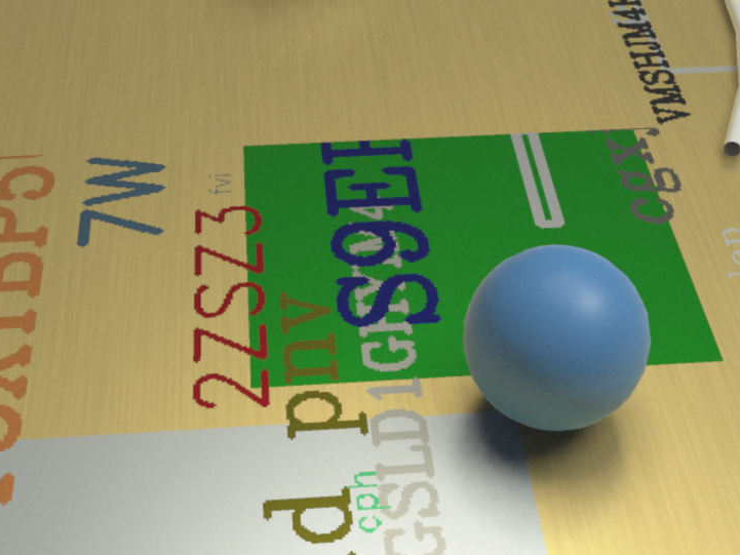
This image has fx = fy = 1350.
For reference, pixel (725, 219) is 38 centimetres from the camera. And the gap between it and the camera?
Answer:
It's 38 centimetres, as stated.
